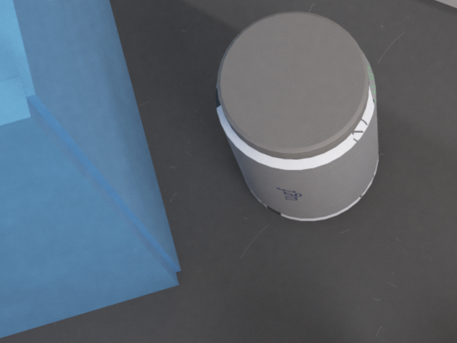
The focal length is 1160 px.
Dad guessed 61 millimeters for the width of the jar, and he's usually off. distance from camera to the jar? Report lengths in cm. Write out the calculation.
True span ≈ 8.5 cm
Edge pixels: (220, 119), (376, 112)
Span in pixels = √((376 − 220)² + (119 − 112)²) = 156 px
Depth = focal length × true span ÷ span in pixels = 1160 × 8.5 ÷ 156 = 63.2 cm
